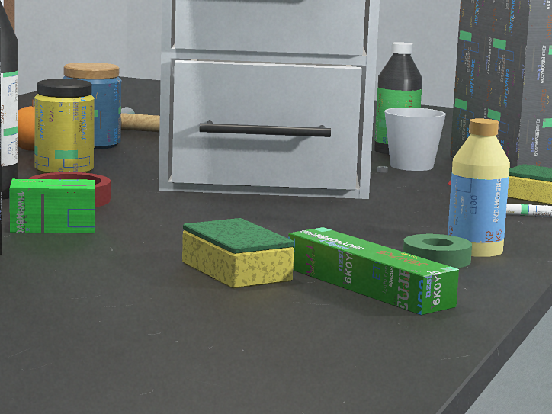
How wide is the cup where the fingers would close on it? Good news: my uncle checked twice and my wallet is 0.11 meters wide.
0.07 meters

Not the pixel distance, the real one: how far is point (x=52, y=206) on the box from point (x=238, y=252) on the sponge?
0.28 meters

